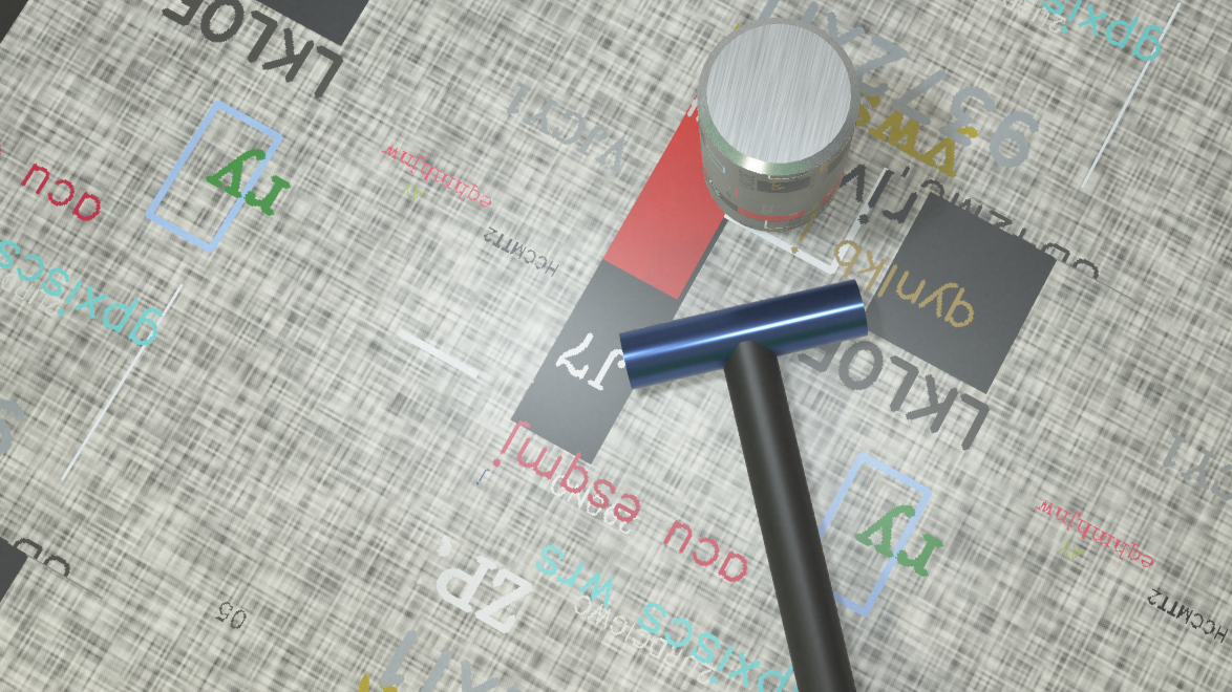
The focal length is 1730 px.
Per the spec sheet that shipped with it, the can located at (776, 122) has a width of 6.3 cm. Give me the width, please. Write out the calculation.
Physical size ≈ 6.3 cm, as given
No estimate is needed, so the answer is 6.3 cm.
